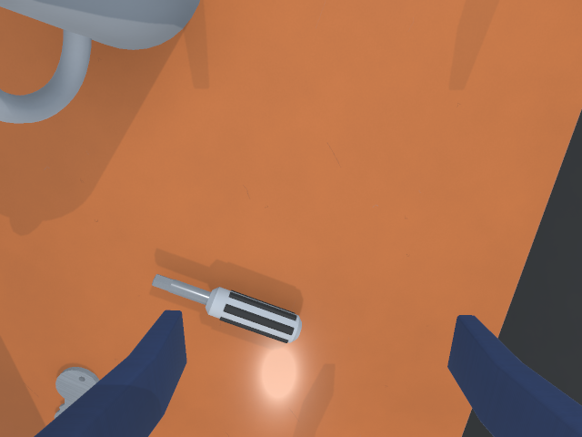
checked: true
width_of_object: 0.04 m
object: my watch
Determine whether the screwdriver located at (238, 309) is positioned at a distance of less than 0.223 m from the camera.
yes

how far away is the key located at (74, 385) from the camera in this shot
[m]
~0.217 m

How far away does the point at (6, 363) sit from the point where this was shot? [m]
~0.216 m

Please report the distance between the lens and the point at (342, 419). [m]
~0.228 m

